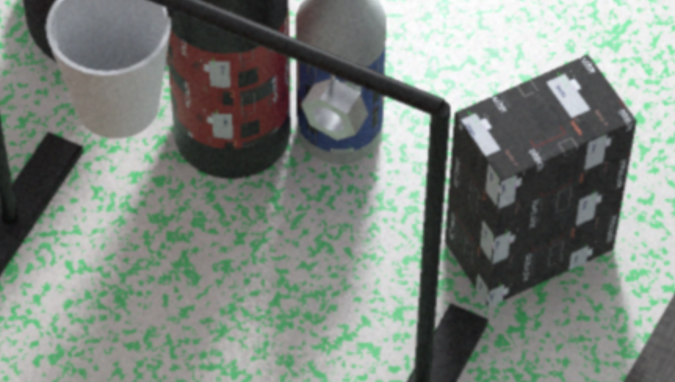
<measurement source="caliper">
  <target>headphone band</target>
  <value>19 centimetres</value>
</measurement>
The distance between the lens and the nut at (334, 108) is 151 centimetres.
